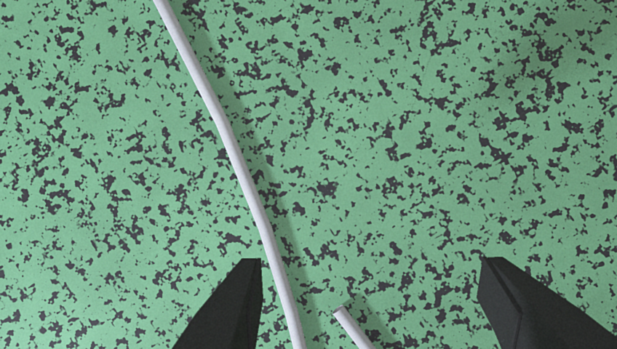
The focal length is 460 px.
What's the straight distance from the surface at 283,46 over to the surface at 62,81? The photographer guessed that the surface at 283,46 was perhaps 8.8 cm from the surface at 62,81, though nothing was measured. 10.4 cm
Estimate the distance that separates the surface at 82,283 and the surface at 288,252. 9.7 cm
